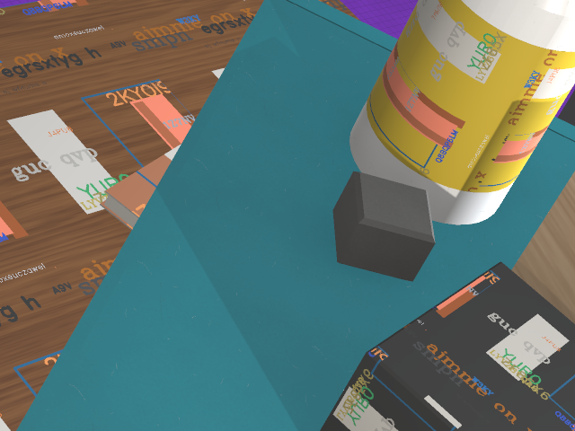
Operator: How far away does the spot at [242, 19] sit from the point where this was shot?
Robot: 1.209m
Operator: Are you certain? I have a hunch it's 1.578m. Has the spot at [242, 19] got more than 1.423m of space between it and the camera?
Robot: No
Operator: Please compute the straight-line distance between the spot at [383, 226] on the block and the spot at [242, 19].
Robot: 0.706m
